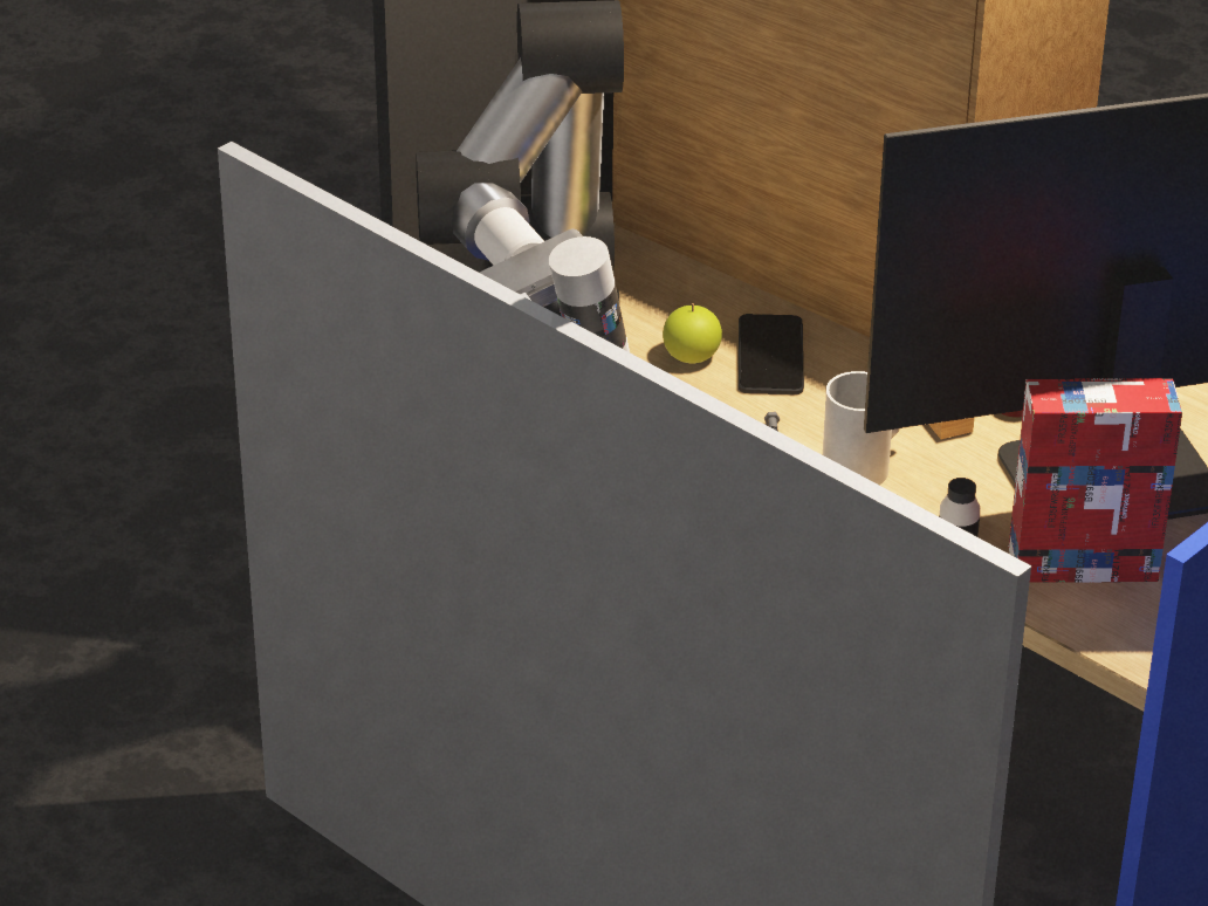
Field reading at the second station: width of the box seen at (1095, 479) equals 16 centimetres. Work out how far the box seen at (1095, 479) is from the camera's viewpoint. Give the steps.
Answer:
True size ≈ 16.0 cm (as stated)
Edges: (1016, 471), (1171, 487)
Size in the image = √((1171 − 1016)² + (487 − 471)²) = 156 px
Focal length ≈ 3150 px
Depth = focal length × true size / size in the image = 3150 × 16.0 / 156 = 323.1 cm
